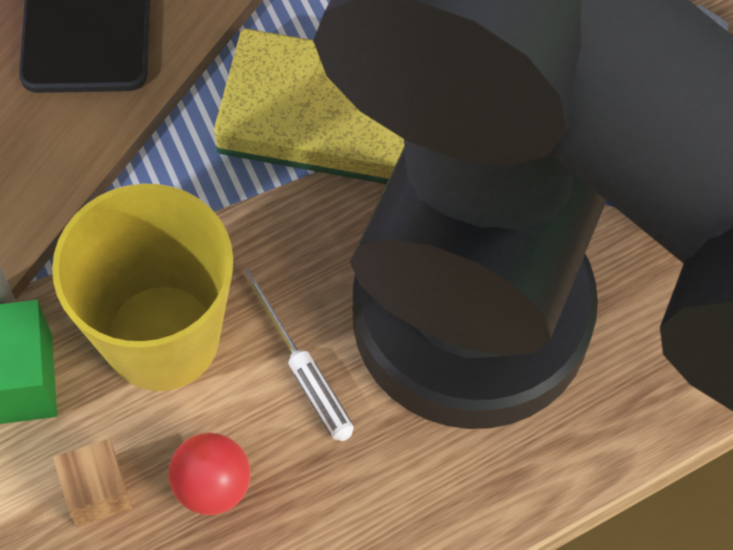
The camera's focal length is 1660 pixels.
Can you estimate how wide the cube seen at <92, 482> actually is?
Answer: 29 millimetres.
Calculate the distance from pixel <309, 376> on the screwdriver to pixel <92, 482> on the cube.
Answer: 121 millimetres.
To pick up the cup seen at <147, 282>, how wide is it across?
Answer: 84 millimetres.
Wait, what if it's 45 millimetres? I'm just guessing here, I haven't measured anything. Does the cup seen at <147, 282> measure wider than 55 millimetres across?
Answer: Yes.
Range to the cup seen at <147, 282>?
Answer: 862 millimetres.
